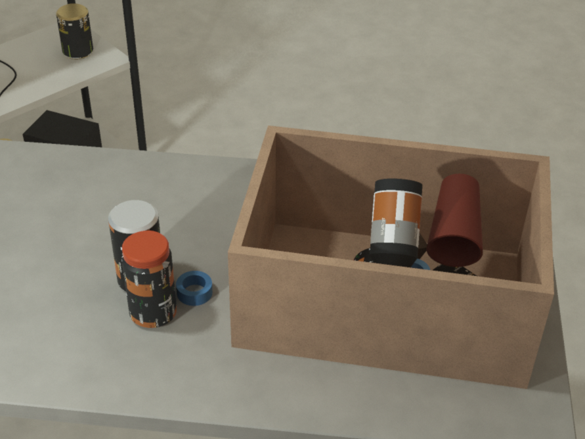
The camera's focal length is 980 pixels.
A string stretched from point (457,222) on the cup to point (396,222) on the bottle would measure 9 cm.
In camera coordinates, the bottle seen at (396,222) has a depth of 121 cm.
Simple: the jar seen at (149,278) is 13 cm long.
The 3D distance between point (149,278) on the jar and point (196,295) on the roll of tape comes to 10 cm.
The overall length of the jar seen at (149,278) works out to 13 cm.
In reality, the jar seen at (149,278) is 6 cm wide.
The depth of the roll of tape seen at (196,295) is 131 cm.
